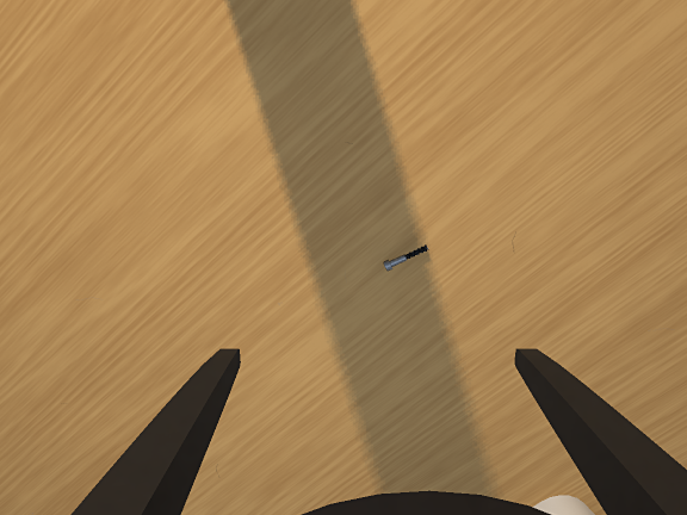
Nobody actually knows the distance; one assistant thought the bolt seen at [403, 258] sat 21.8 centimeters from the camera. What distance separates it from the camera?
24.6 centimeters.
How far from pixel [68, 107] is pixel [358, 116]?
15 centimeters.
